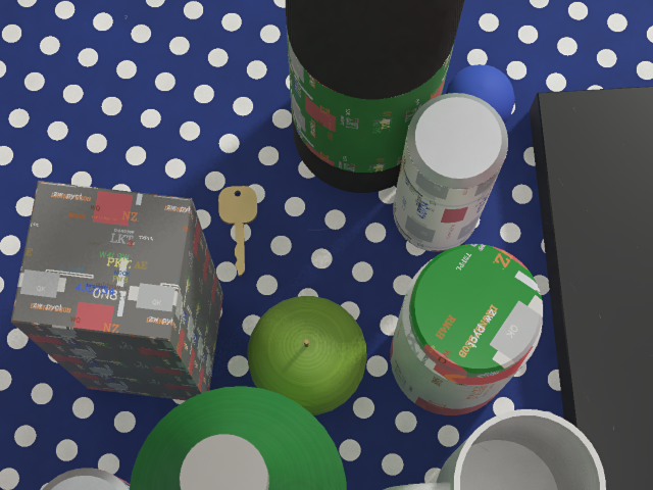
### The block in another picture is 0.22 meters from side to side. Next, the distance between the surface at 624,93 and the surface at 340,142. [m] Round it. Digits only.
0.19

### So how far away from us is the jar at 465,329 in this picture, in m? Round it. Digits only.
0.61

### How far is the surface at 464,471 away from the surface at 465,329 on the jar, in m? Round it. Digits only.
0.15

